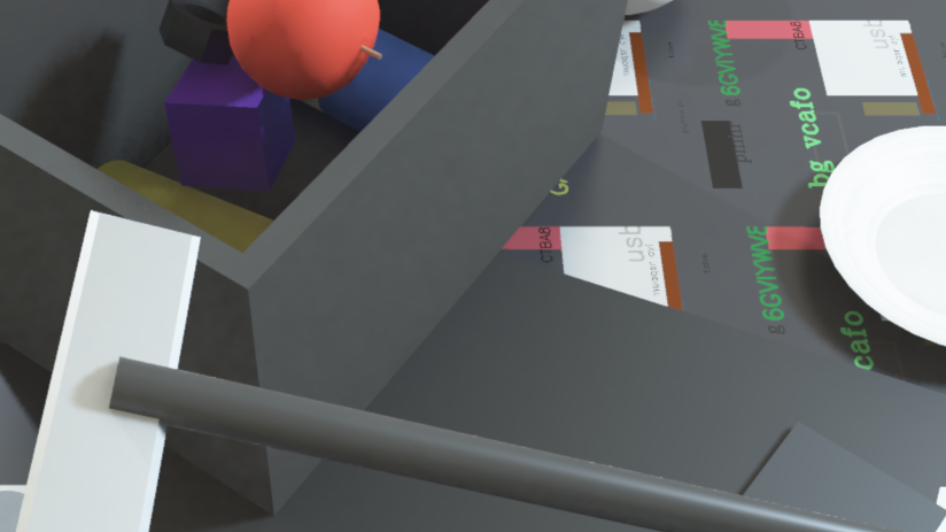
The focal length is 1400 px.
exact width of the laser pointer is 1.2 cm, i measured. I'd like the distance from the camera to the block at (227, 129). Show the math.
Real size ≈ 6.0 cm
Edge pixels: (170, 131), (291, 120)
Size in pixels = √((291 - 170)² + (131 - 120)²) = 121 px
Distance from the camera = focal length × real size / size in pixels = 1400 × 6.0 / 121 = 69.4 cm
